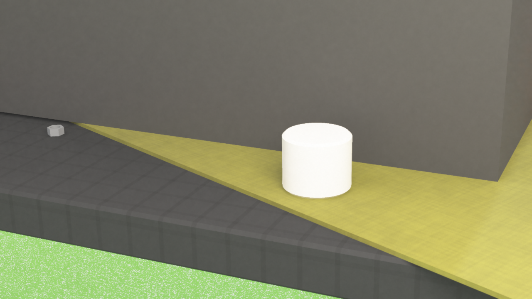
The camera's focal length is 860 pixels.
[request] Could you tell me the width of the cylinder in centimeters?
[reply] 3.7 centimeters
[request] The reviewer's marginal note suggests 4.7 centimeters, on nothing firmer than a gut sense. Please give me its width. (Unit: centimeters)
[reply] 3.7 centimeters
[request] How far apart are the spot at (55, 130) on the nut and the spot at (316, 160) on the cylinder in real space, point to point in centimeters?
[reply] 20.6 centimeters
